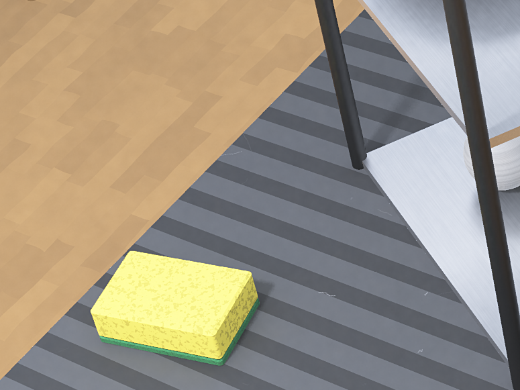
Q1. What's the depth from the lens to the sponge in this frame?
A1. About 1.64 metres.

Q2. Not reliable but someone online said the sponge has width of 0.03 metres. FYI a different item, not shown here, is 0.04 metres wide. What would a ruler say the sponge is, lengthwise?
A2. About 0.11 metres.

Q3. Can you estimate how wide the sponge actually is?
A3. About 0.07 metres.

